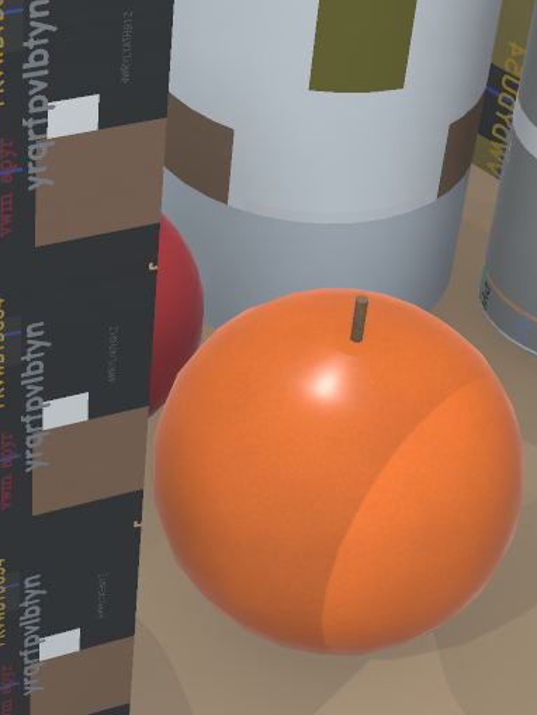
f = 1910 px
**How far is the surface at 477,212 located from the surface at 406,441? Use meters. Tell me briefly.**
0.189 meters

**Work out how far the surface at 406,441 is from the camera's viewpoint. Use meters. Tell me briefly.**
0.374 meters from the camera.

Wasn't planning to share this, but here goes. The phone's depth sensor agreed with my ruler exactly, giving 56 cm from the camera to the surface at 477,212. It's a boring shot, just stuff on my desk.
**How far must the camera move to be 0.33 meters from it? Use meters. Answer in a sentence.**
That would be 0.23 meters.

